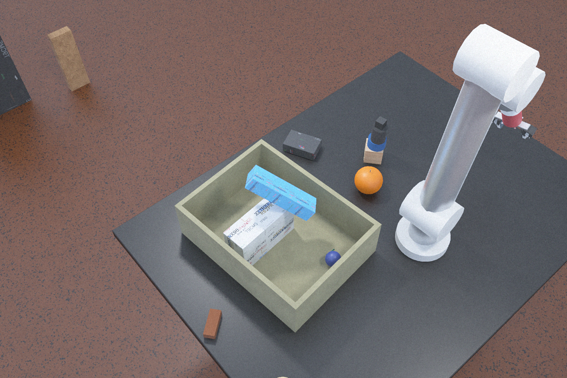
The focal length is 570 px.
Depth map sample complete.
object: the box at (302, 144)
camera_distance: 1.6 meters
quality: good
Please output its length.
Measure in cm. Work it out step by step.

Distance = 160.0 cm (given)
Endpoints: (285, 139), (318, 150)
Size in the image = sqrt((318 - 285)^2 + (150 - 139)^2) = 35 px
True size = distance * size in the image / focal length = 160.0 * 35 / 570 = 9.8 cm
